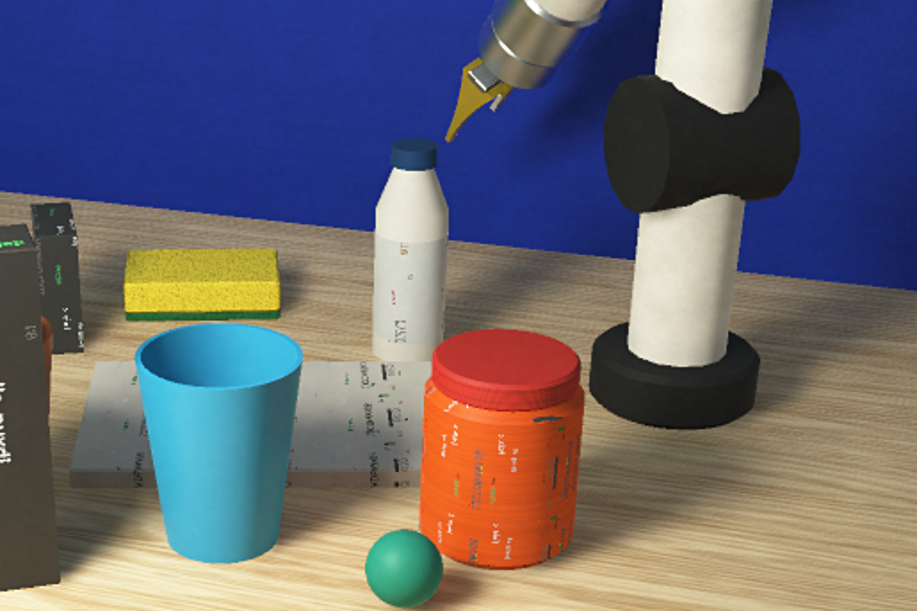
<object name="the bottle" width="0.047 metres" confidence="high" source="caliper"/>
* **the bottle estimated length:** 0.148 metres
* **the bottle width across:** 0.047 metres
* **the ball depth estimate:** 0.84 metres
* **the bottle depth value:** 1.106 metres
